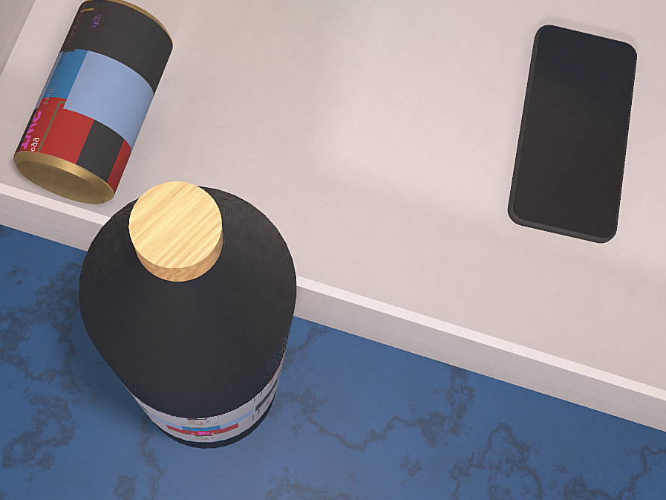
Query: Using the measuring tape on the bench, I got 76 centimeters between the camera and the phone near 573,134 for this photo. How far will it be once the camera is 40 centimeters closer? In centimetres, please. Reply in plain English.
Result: That comes to 36 centimeters.
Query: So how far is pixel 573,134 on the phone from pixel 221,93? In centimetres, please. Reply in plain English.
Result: I get 29.1 centimeters.
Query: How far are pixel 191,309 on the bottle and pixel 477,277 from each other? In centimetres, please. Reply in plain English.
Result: Straight line: 38.9 centimeters.
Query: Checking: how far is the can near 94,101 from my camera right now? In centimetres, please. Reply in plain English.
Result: It's 65.9 centimeters away.
